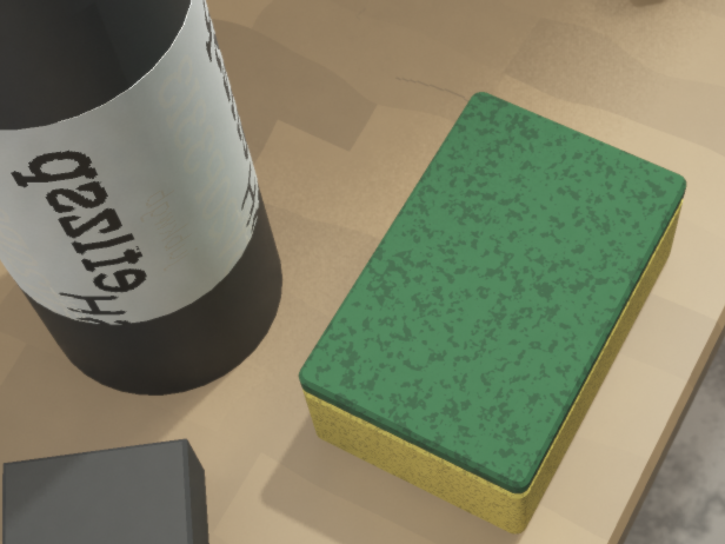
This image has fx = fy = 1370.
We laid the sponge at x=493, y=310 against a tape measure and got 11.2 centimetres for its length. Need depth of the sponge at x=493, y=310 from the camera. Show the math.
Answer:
Physical size: about 11.2 cm, as given
Opposite edges: (398, 478), (580, 132)
Size in the image = sqrt((580 - 398)^2 + (478 - 132)^2) = 391 px
Depth = focal length * physical size / size in the image = 1370 * 11.2 / 391 = 39.2 cm
